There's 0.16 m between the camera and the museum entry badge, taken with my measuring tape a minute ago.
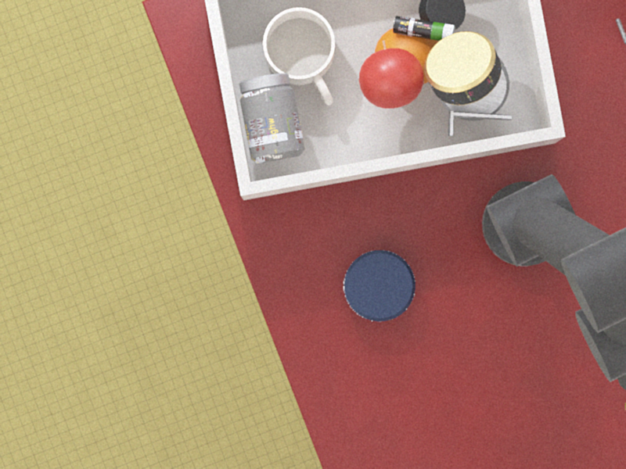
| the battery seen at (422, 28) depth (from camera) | 2.89 m |
